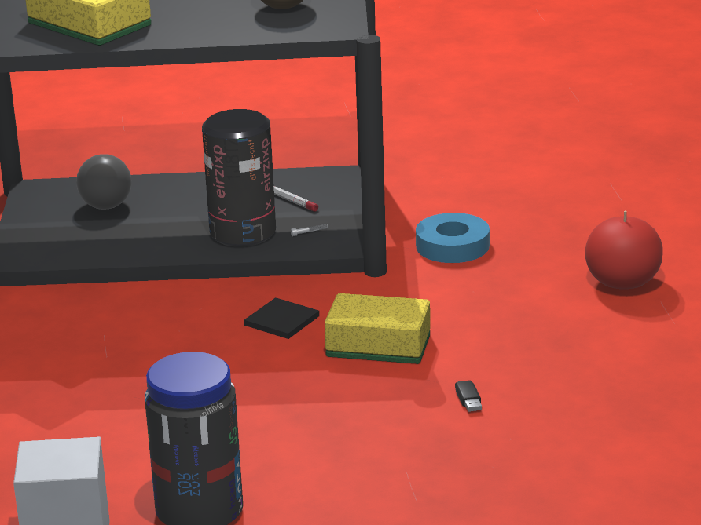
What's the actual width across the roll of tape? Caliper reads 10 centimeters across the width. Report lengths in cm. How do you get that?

True size = 10.0 cm (your figure)
Answer: 10.0 cm
